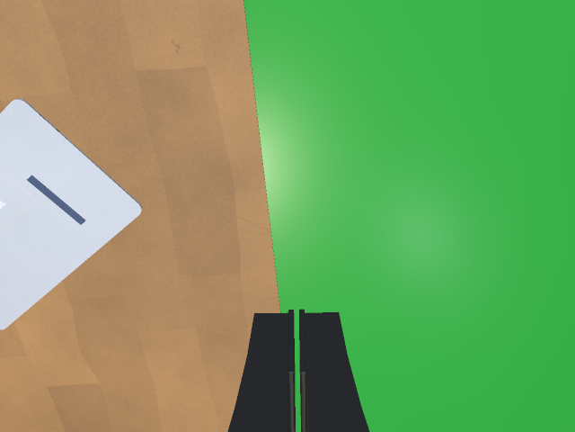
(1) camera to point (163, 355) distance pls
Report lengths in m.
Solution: 0.217 m
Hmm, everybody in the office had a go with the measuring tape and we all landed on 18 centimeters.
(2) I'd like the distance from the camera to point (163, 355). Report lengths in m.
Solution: 0.18 m
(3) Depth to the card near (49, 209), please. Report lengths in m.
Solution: 0.152 m
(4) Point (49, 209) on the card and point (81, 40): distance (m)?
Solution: 0.051 m
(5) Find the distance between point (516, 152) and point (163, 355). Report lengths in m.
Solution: 0.131 m
